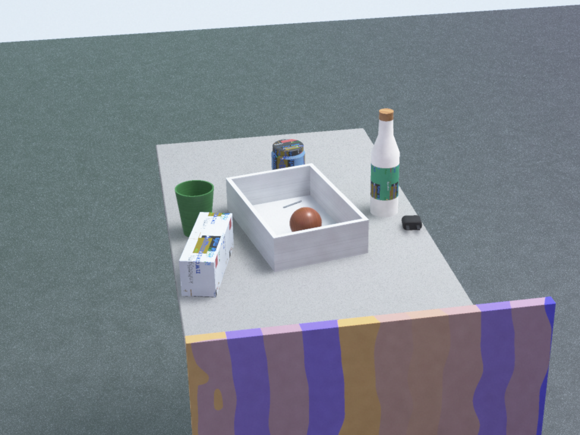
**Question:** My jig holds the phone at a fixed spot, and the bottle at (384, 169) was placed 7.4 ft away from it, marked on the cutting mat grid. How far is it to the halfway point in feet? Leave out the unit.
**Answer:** 3.7

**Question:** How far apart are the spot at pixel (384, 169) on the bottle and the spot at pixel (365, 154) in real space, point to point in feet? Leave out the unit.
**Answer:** 1.2

